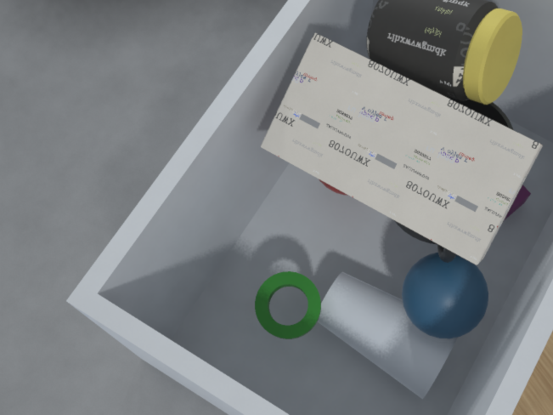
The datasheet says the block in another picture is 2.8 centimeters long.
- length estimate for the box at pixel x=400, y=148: 17.2 centimeters
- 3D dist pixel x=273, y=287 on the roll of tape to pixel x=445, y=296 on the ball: 13.8 centimeters
